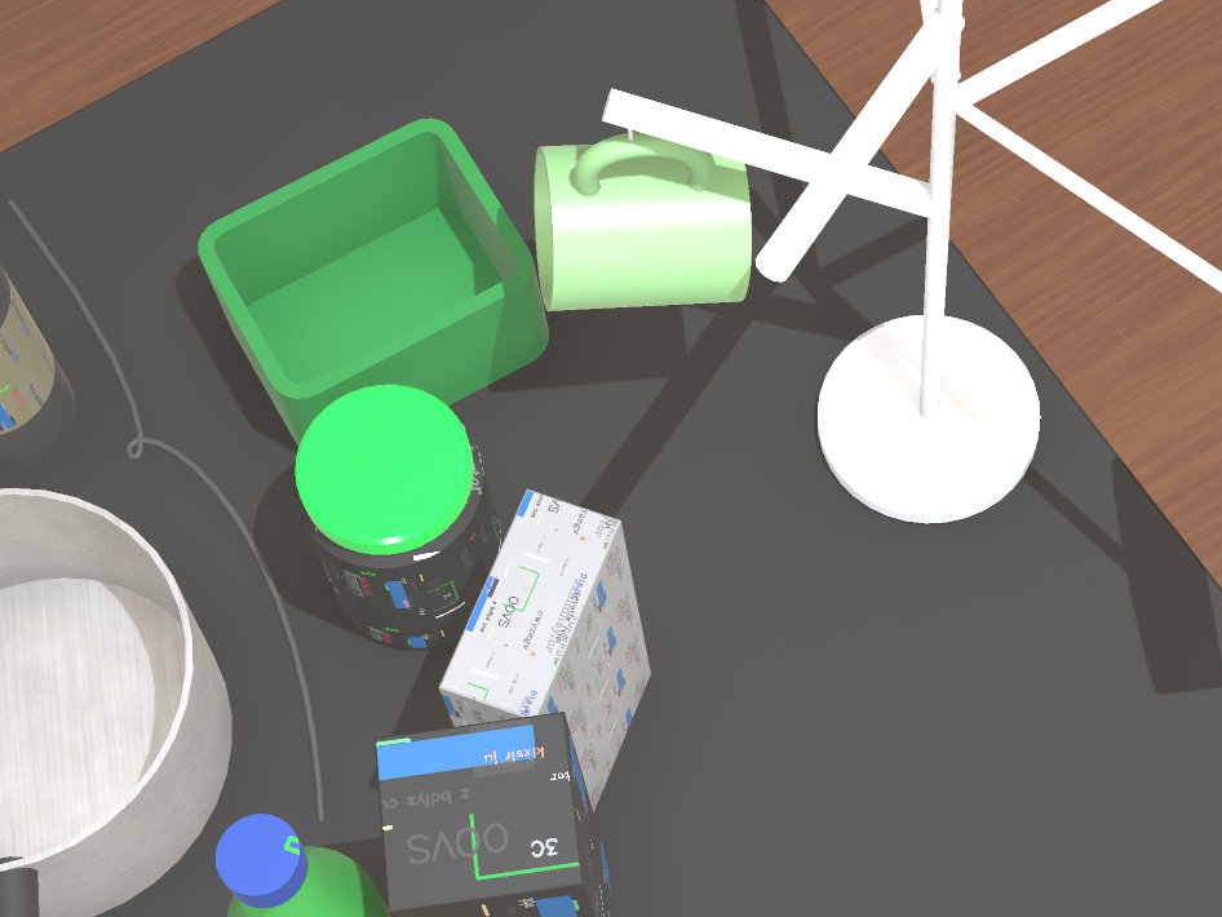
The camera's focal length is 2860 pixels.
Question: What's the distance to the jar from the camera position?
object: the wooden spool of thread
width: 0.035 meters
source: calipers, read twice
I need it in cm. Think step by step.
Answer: Real size: about 7.7 cm
Edge pixels: (314, 545), (489, 487)
Size in the image = sqrt((489 - 314)^2 + (545 - 487)^2) = 184 px
Distance = focal length * real size / size in the image = 2860 * 7.7 / 184 = 119.7 cm
